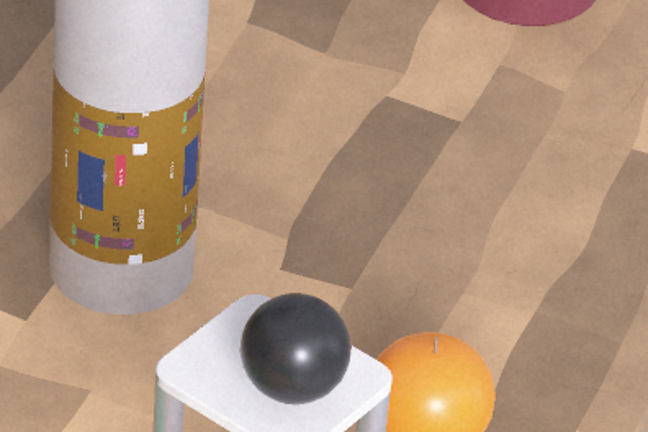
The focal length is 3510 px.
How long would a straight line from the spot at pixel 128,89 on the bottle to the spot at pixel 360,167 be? Roughly 0.9 feet
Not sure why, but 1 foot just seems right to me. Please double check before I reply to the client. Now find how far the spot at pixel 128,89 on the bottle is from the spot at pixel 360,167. Roughly 0.9 feet
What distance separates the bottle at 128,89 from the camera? Roughly 6.5 feet
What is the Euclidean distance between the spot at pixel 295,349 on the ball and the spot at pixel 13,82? Roughly 1.8 feet
